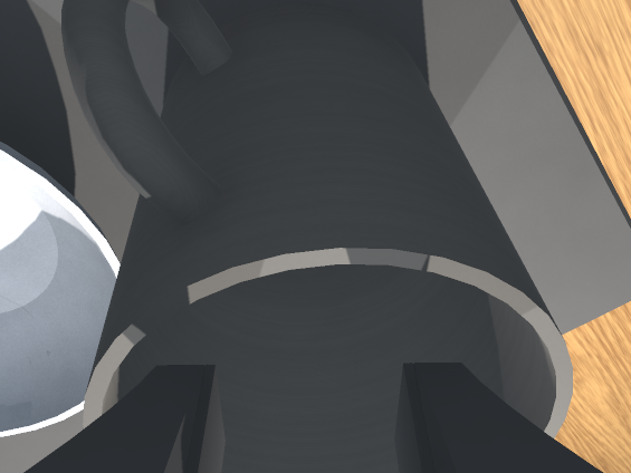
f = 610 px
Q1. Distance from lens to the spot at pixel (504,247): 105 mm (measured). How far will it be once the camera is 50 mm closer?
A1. 55 mm

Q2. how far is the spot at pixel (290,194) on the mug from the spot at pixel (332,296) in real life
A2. 108 mm

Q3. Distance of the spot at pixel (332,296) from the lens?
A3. 201 mm

